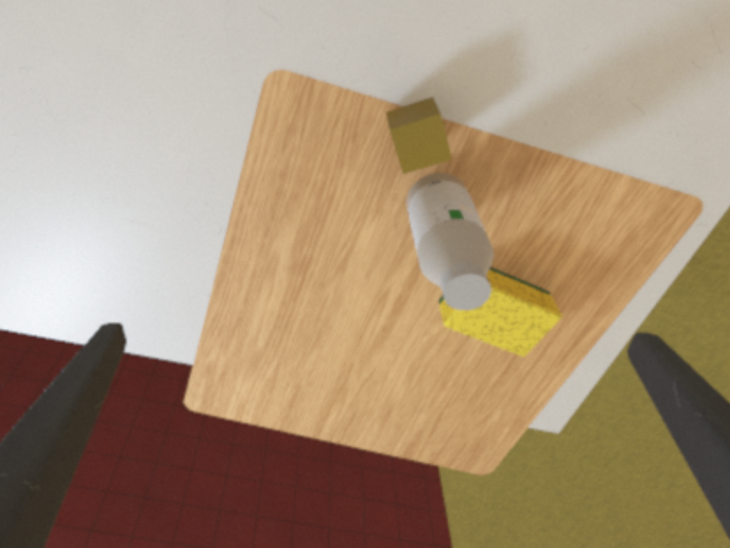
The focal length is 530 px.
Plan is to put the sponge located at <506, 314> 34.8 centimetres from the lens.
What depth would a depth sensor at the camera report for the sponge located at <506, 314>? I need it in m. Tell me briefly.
The camera sees the sponge located at <506, 314> at a depth of 0.479 m.
